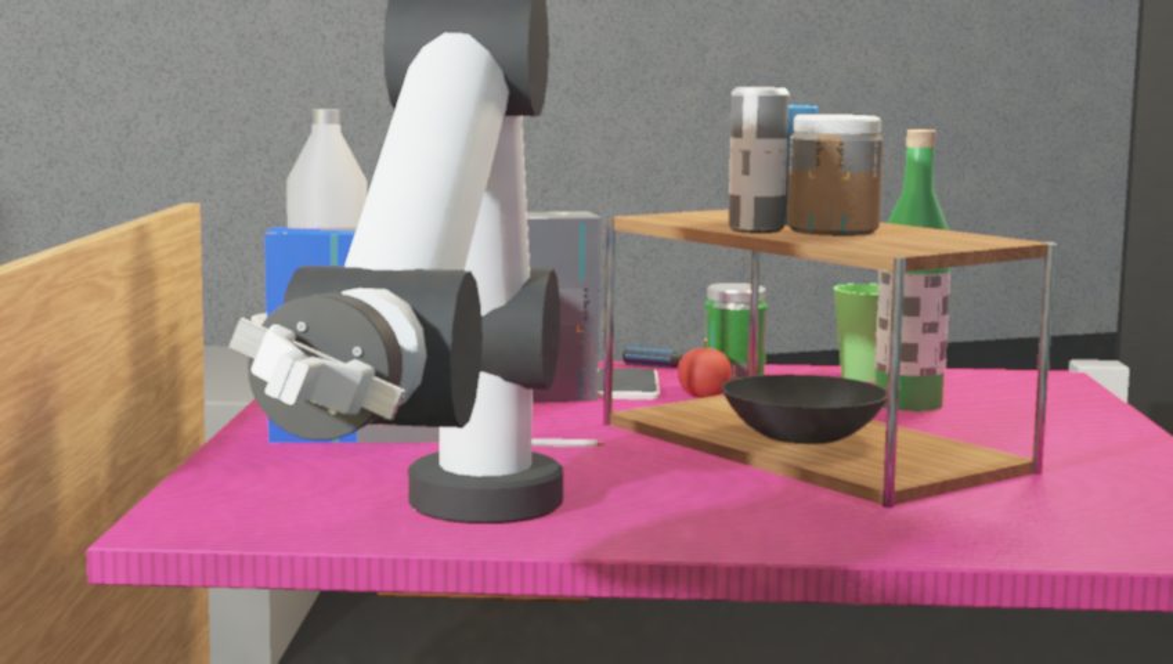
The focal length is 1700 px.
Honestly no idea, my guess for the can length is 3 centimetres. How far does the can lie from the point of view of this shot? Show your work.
Actual span ≈ 13.4 cm
Edge pixels: (756, 233), (760, 88)
Span in the image = √((760 - 756)² + (233 - 88)²) = 145 px
Depth = focal length · actual span / span in the image = 1700 · 13.4 / 145 = 157.1 cm
